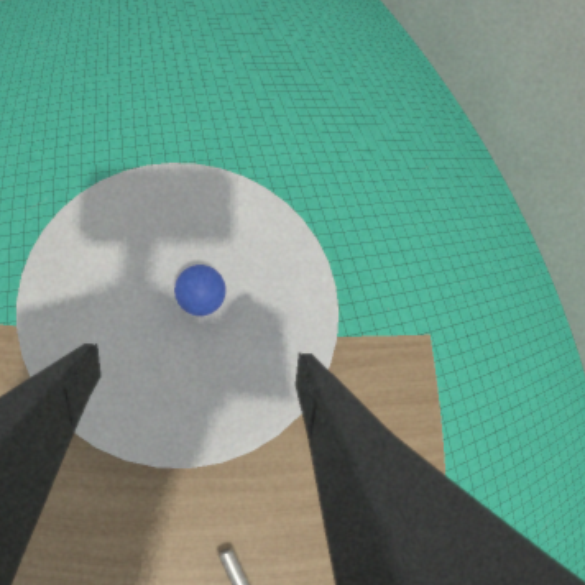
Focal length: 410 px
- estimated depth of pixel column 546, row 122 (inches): 11.6
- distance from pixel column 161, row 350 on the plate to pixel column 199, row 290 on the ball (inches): 1.7
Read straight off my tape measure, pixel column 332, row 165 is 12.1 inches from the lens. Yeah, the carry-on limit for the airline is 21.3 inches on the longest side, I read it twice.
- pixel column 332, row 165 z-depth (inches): 12.1
